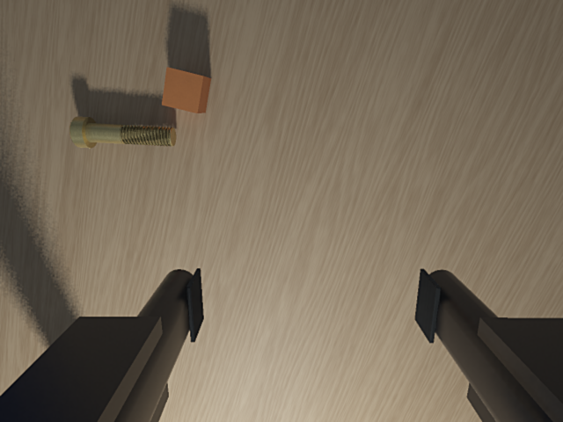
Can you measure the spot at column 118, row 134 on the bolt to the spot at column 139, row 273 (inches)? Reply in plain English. The straight-line distance between the spot at column 118, row 134 on the bolt and the spot at column 139, row 273 is 5.3 in.
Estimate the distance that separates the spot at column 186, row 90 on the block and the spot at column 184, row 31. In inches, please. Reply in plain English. Taking depth into account, the spot at column 186, row 90 on the block and the spot at column 184, row 31 are 2.1 in apart.
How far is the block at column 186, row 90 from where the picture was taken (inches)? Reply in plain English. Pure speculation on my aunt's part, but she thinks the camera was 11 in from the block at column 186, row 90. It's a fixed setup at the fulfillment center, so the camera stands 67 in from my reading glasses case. The block at column 186, row 90 sits 10.4 in from the camera.
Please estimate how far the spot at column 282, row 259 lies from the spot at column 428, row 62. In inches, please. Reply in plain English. The segment joining the spot at column 282, row 259 and the spot at column 428, row 62 has a length of 8.1 in.
